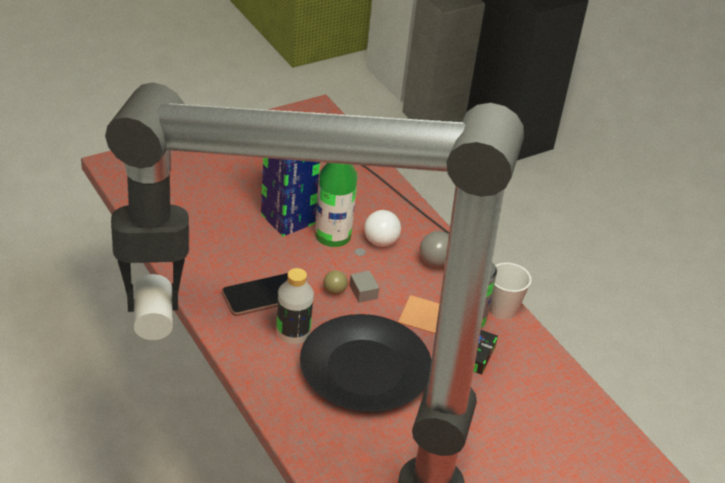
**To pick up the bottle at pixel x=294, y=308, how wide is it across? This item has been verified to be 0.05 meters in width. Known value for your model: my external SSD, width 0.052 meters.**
0.05 meters.

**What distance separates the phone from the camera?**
1.89 meters.

